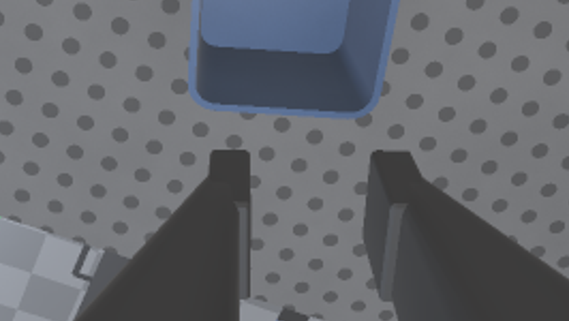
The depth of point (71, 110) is 251 mm.
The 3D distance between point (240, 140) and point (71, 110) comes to 73 mm.
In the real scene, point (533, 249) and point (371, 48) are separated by 160 mm, point to point.
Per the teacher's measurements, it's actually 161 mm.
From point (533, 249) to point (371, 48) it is 161 mm.
